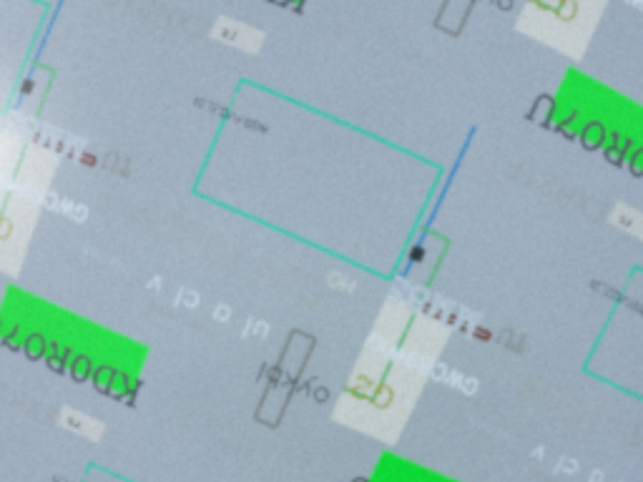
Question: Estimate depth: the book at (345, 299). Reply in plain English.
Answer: The camera sees the book at (345, 299) at a depth of 0.11 m.

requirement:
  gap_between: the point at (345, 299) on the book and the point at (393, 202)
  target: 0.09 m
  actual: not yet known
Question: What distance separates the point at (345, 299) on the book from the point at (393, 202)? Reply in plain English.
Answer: From the point at (345, 299) on the book to the point at (393, 202) it is 0.015 m.

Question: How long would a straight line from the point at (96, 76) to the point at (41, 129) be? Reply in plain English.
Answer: A string stretched from the point at (96, 76) to the point at (41, 129) would measure 0.011 m.

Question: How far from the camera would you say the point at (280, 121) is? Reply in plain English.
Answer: The point at (280, 121) sits 0.108 m from the camera.

